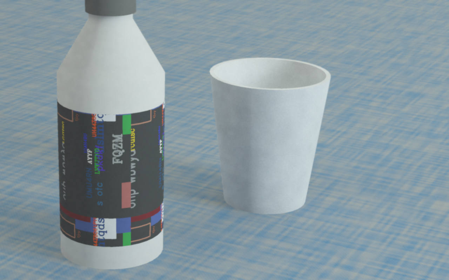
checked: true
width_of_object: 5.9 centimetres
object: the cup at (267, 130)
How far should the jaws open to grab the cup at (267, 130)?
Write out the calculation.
Actual size = 5.9 cm (your figure)
There's nothing to calculate: the width is 5.9 cm.
